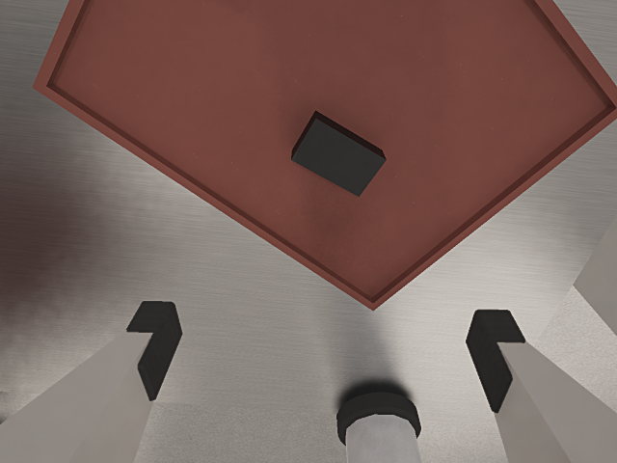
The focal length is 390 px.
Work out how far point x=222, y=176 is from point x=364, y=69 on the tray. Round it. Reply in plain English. They're about 12 cm apart.
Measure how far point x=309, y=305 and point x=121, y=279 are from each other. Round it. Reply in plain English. approx 16 cm
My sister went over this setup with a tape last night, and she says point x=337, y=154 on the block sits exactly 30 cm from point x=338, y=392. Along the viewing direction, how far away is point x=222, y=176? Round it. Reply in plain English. The depth is 30 cm.
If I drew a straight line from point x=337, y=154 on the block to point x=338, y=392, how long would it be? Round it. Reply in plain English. I get 30 cm.
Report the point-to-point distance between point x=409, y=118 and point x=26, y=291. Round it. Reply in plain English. It comes to 38 cm.
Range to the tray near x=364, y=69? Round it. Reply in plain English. Depth: 26 cm.
